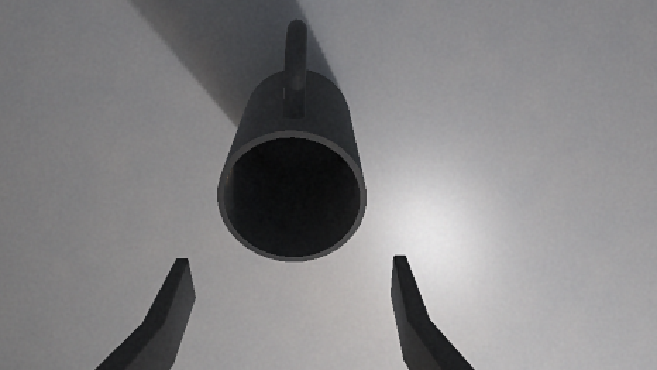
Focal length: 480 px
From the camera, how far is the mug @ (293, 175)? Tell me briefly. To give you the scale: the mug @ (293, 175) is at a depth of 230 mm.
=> You said it's 230 mm.
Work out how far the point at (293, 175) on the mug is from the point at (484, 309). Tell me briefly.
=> I get 147 mm.
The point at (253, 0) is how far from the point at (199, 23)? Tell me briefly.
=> Straight line: 25 mm.
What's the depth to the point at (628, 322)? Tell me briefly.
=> 295 mm.
